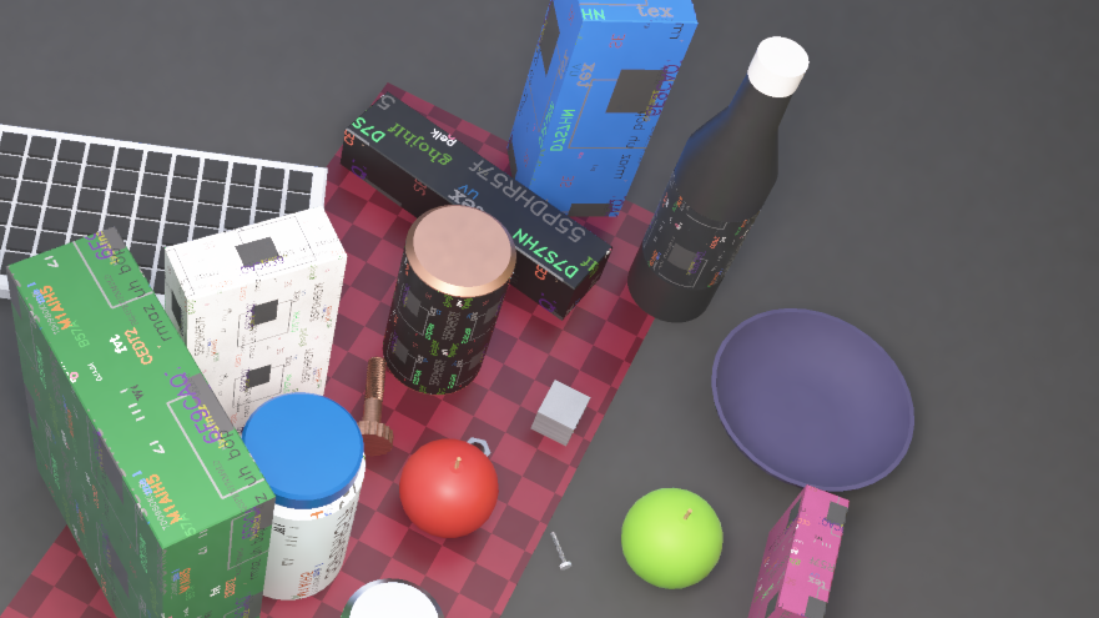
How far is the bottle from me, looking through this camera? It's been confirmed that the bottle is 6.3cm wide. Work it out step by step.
True size ≈ 6.3 cm (given)
Opposite edges: (680, 157), (765, 200)
Size in pixels = sqrt((765 - 680)^2 + (200 - 157)^2) = 95 px
Focal length ≈ 1530 px
Distance = focal length * true size / size in pixels = 1530 * 6.3 / 95 = 101.5 cm
